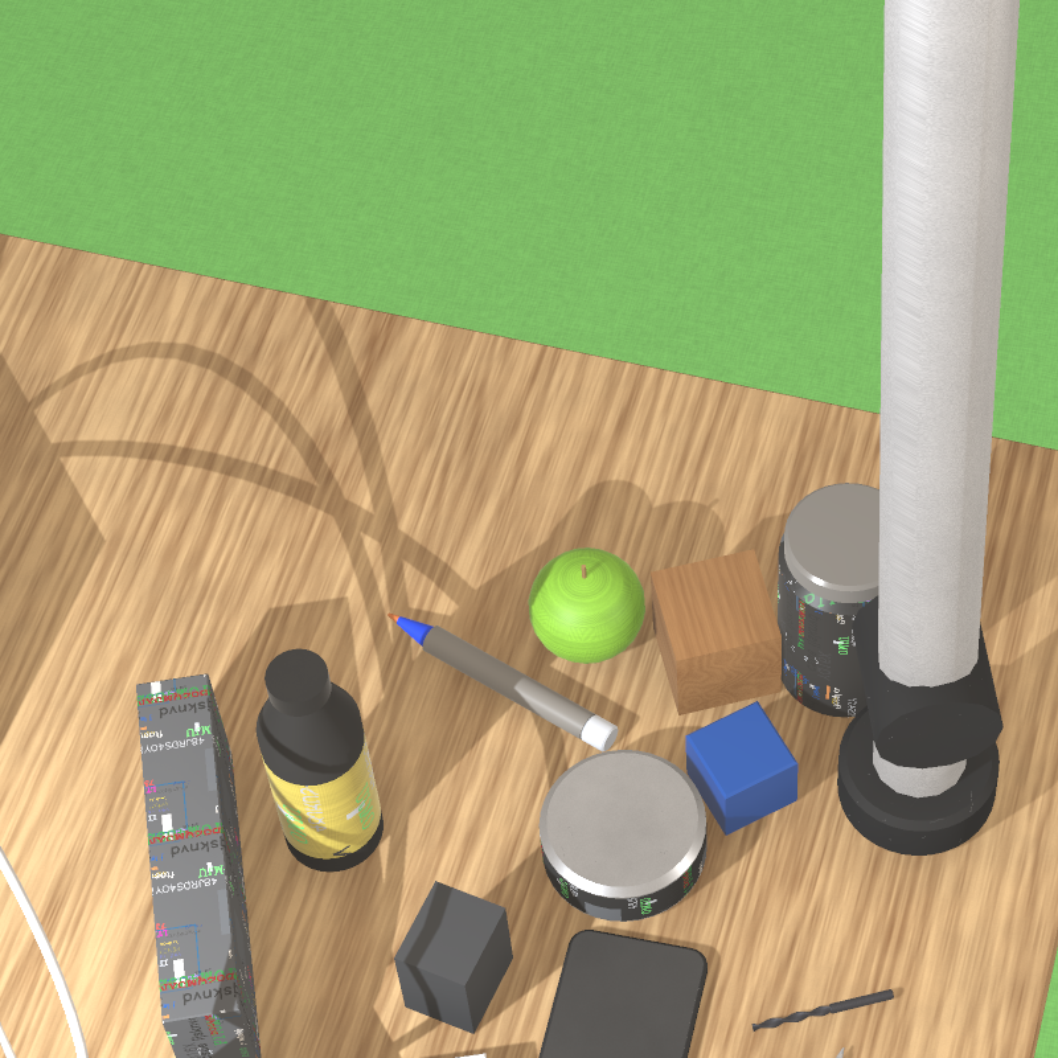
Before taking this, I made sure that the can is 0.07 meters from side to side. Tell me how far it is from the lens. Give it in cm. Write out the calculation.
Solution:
Physical span = 7.0 cm (your figure)
Endpoints: (540, 835), (706, 835)
Apparent span = 706 - 540 = 166 px
Focal length: about 3010 px
Depth = focal length * physical span / apparent span = 3010 * 7.0 / 166 = 126.9 cm
